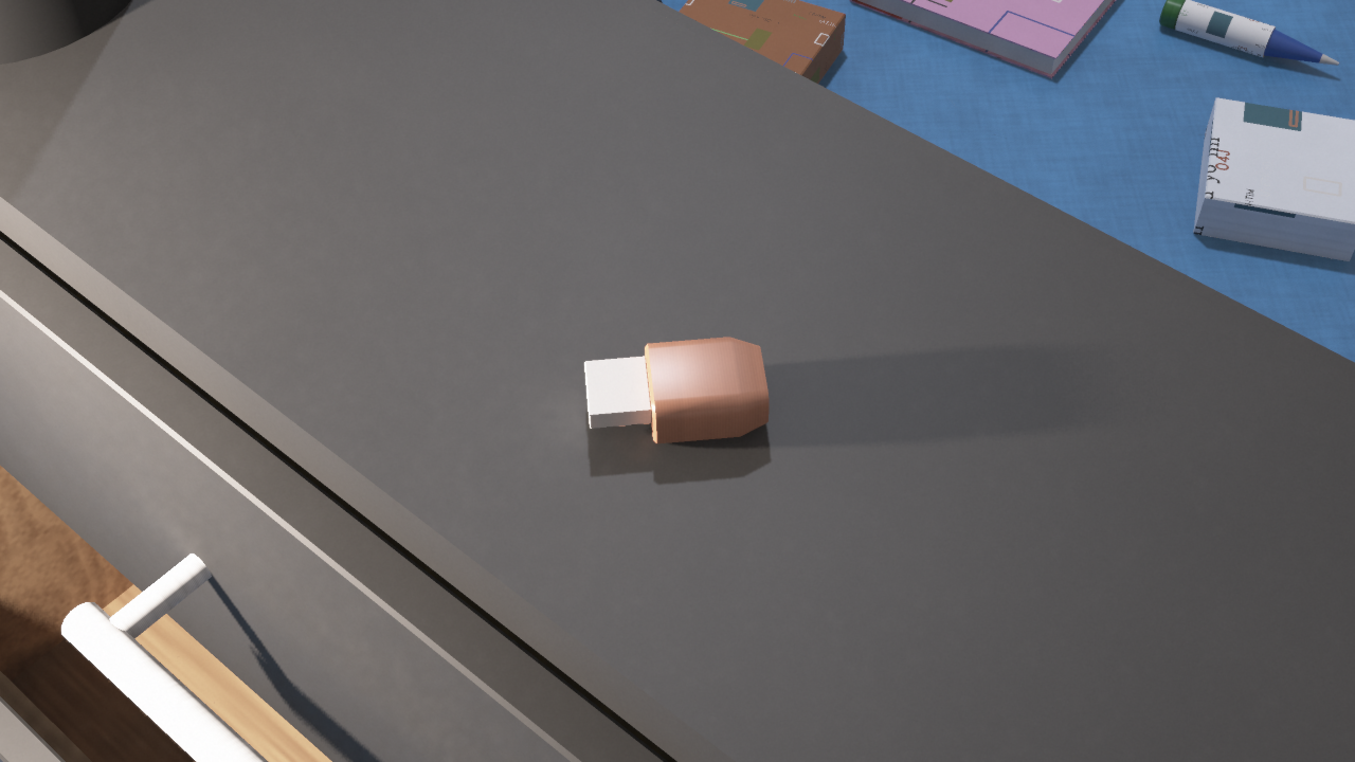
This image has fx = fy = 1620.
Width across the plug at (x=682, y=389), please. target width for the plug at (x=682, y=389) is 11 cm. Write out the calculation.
Depth ≈ 32.7 cm
Edges: (673, 342), (681, 441)
Size in pixels = √((681 − 673)² + (441 − 342)²) = 99 px
Physical size = depth × size in pixels ÷ focal length = 32.7 × 99 ÷ 1620 = 2.0 cm
